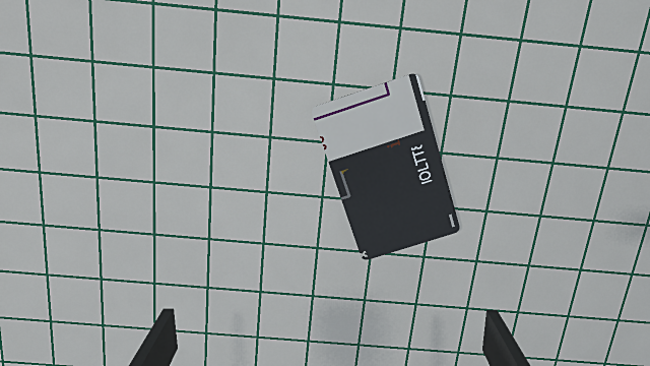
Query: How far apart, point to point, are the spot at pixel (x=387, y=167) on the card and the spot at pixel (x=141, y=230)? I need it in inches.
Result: 5.2 inches
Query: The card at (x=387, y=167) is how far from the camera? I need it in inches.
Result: 9.7 inches
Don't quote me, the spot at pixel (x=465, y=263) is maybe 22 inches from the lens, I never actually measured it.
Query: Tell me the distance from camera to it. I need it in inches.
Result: 10.4 inches
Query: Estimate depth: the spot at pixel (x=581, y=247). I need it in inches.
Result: 10.3 inches
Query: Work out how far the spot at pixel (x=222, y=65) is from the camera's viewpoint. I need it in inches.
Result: 9.2 inches
